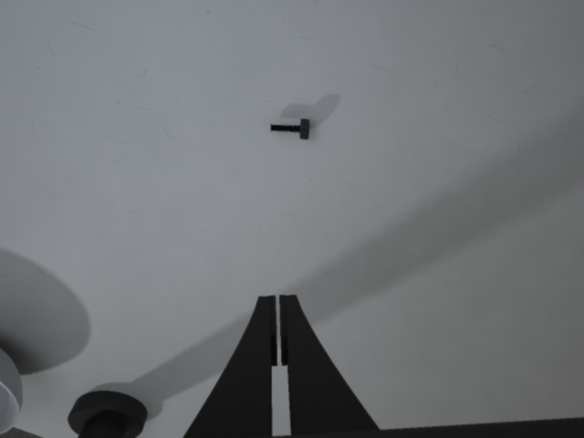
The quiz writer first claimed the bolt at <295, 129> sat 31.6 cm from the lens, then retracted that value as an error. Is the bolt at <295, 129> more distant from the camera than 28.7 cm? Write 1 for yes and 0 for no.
0
